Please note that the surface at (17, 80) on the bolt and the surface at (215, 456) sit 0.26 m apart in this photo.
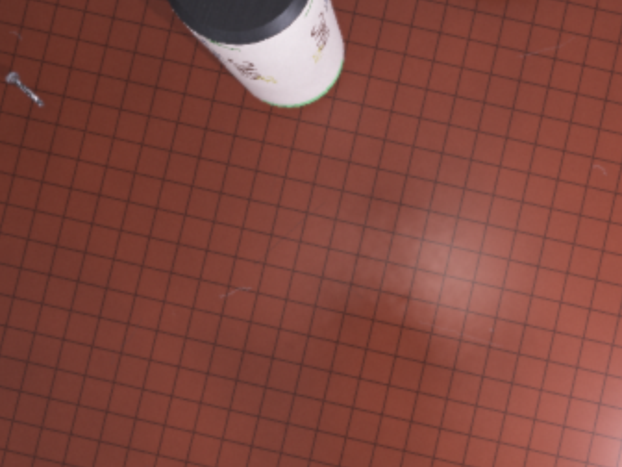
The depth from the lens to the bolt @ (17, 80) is 0.43 m.
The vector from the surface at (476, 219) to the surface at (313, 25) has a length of 0.16 m.
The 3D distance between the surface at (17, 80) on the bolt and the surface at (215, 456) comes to 0.26 m.
